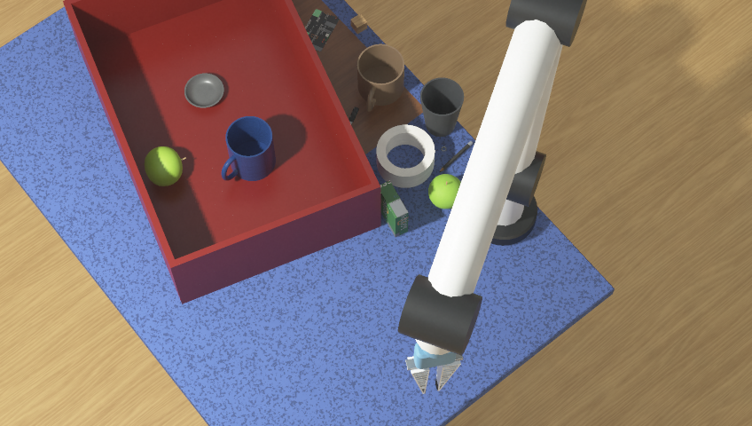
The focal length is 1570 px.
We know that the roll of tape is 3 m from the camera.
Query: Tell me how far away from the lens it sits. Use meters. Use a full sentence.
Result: The roll of tape has a depth from the camera of 3 m.
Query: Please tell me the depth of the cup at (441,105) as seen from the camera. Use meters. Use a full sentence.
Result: The camera is separated from the cup at (441,105) by 3.03 m.
